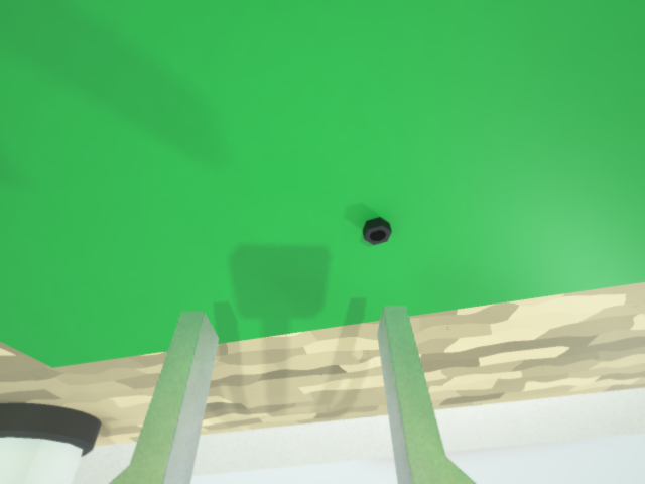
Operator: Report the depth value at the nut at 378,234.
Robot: 137 mm
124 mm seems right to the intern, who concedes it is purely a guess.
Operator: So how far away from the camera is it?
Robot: 137 mm
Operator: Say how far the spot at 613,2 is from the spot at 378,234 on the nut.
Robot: 90 mm
